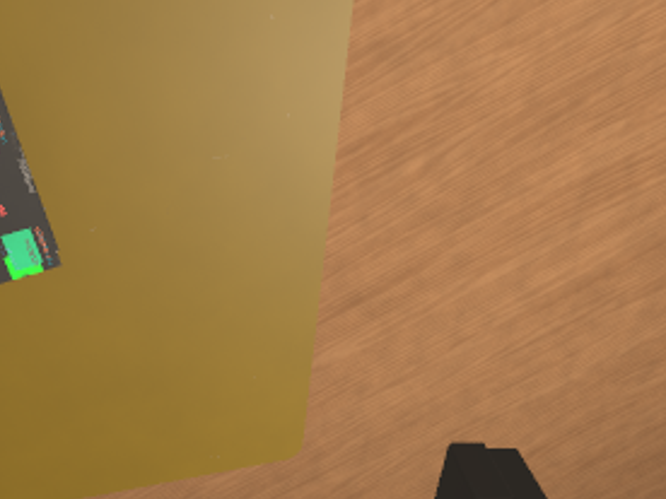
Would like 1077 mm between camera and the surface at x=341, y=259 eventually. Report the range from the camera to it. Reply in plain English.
In camera coordinates, the surface at x=341, y=259 has a depth of 1361 mm.

